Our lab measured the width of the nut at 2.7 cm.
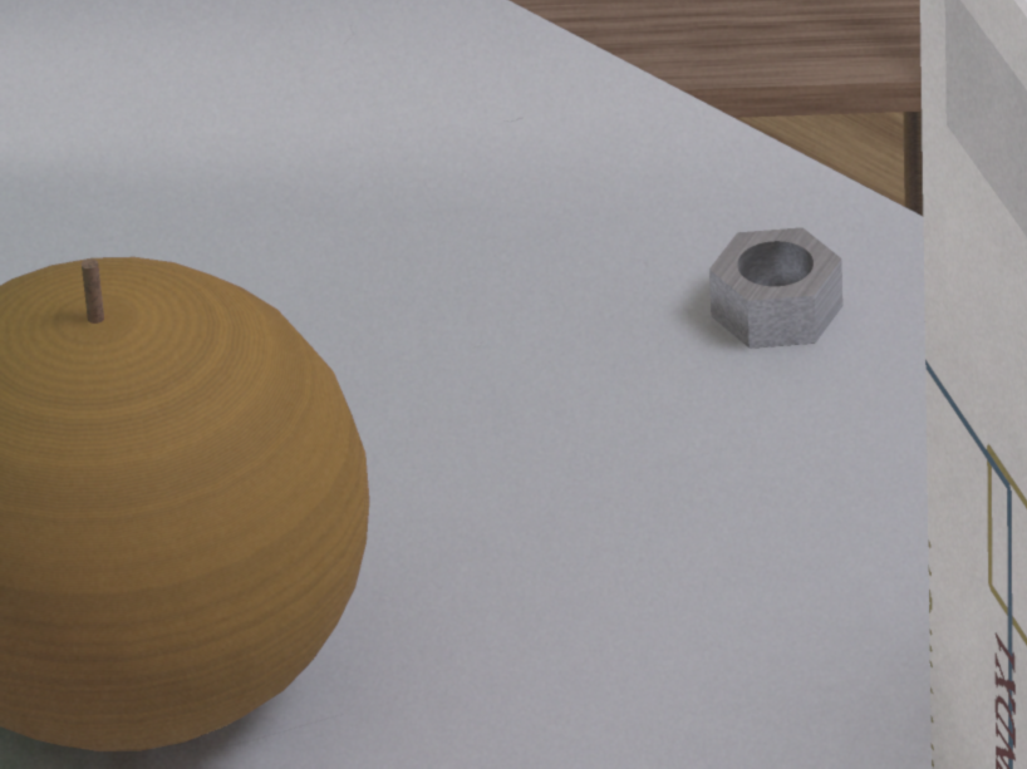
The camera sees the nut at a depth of 126.4 cm.
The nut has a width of 2.7 cm.
